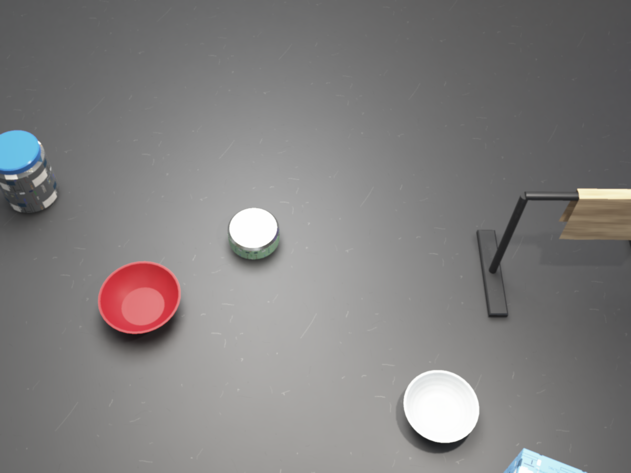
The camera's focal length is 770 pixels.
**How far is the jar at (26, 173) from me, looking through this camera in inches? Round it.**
About 48 in

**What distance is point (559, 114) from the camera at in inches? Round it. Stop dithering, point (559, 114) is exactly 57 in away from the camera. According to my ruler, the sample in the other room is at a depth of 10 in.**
57 in

